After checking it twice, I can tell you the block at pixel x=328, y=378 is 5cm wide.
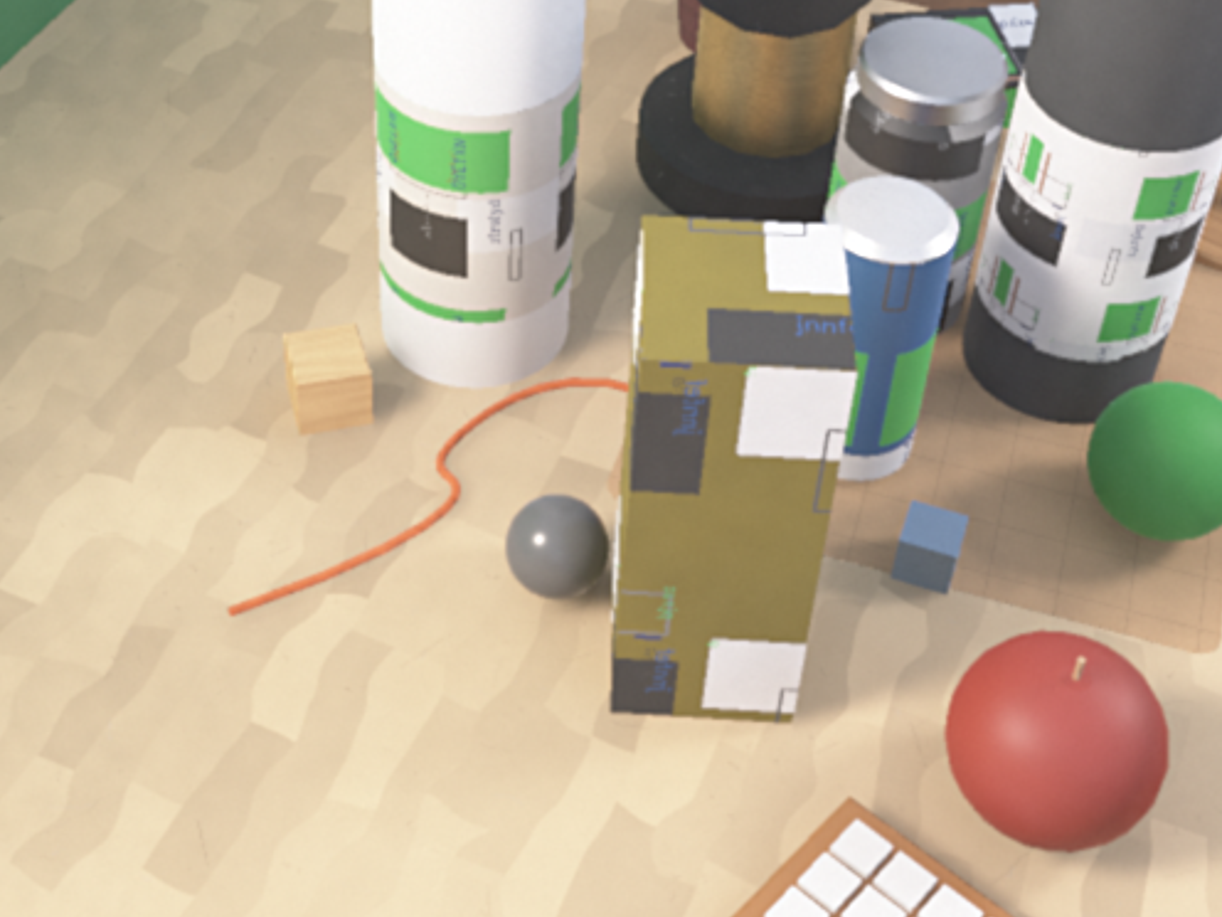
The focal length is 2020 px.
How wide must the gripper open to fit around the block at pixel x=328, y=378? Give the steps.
Actual span = 5.0 cm (as stated)
Answer: 5.0 cm
